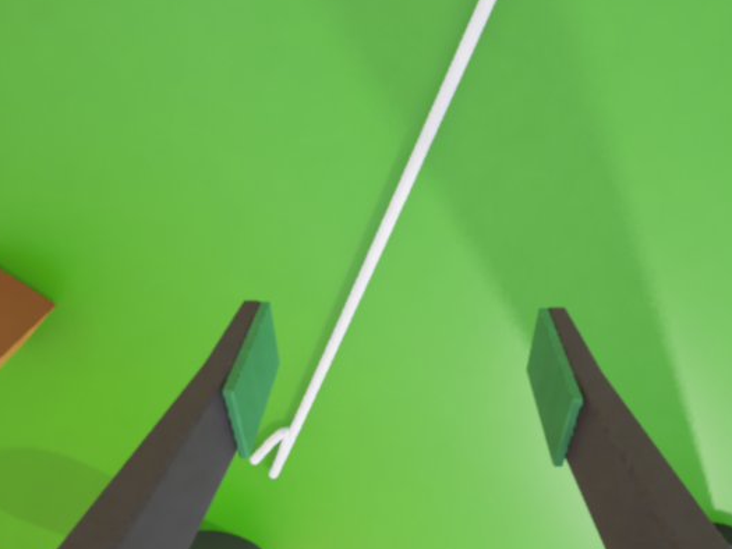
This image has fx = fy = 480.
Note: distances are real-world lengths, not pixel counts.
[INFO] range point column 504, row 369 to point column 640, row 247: 0.11 m
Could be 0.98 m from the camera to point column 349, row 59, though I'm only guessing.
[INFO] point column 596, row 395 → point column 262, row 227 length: 0.19 m
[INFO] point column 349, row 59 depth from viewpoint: 0.2 m
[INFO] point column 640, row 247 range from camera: 0.24 m
